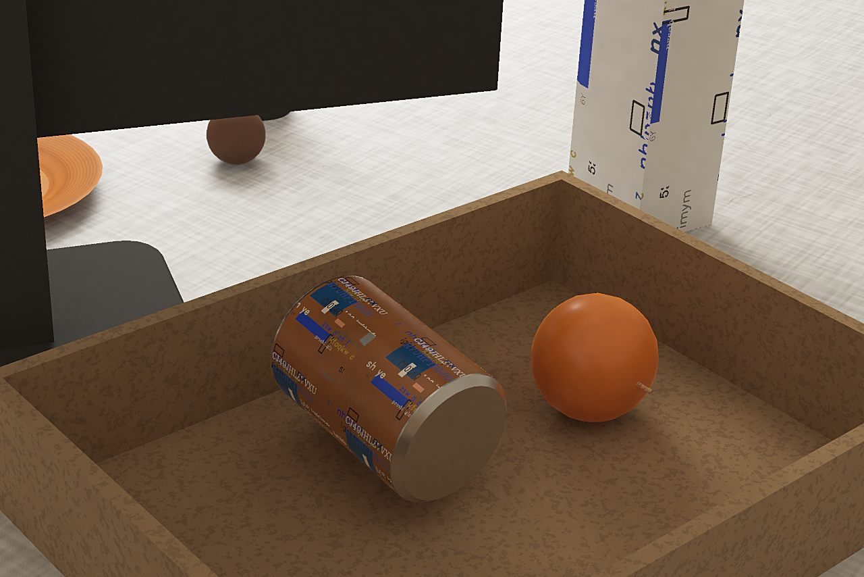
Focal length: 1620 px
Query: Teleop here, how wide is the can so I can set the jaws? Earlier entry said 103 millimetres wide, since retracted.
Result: The can measures 73 millimetres across.
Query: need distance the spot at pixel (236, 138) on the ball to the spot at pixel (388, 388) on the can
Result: Straight-line distance, the spot at pixel (236, 138) on the ball to the spot at pixel (388, 388) on the can: 419 millimetres.
